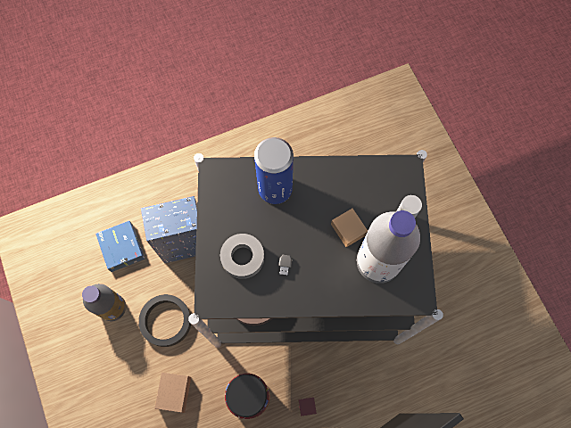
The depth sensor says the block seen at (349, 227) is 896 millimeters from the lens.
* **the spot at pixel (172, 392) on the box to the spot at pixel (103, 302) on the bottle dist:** 211 millimeters
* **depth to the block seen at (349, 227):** 896 millimeters
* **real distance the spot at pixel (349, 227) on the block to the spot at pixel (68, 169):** 1350 millimeters
